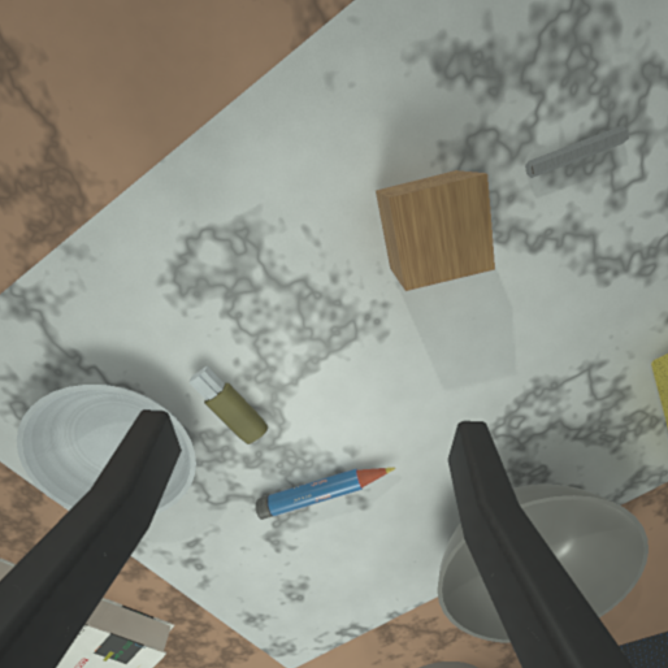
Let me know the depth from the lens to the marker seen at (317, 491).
10.3 inches
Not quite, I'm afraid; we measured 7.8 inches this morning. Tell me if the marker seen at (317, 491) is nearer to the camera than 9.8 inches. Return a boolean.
True
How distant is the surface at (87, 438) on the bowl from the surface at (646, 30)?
10.5 inches
